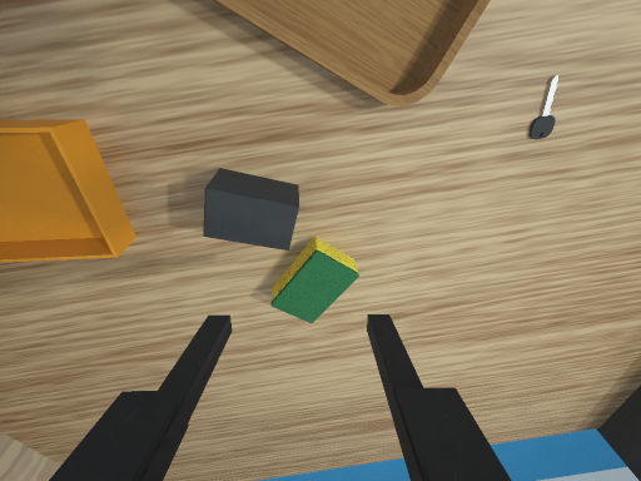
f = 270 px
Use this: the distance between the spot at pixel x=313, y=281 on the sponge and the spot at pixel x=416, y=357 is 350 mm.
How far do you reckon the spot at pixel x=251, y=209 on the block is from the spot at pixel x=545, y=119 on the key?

364 mm

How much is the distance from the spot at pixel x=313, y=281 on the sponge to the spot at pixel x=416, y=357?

350 mm

